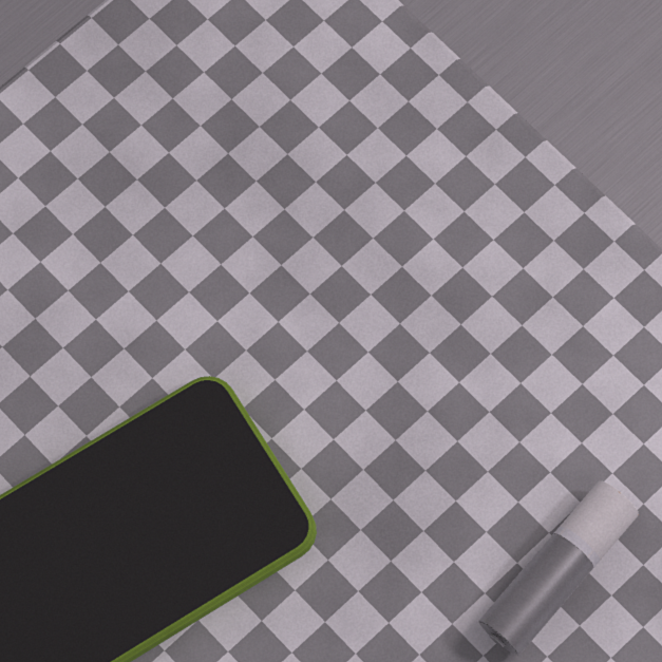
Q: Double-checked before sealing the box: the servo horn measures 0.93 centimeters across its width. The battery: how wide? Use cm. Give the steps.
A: Depth ≈ 74.3 cm
Edge pixels: (538, 550), (577, 584)
Apparent size = sqrt((577 - 538)^2 + (584 - 550)^2) = 52 px
Focal length ≈ 2170 px
True size = depth * apparent size / focal length = 74.3 * 52 / 2170 = 1.8 cm
